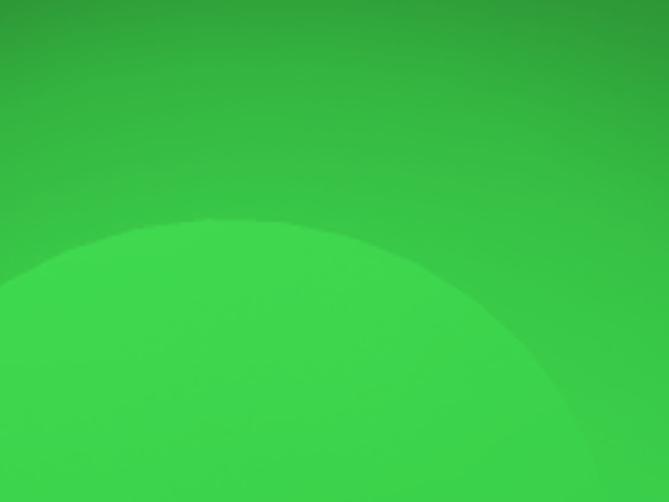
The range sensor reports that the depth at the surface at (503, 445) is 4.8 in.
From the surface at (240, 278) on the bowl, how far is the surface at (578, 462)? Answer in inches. 1.5
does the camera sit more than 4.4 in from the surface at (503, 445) Yes.
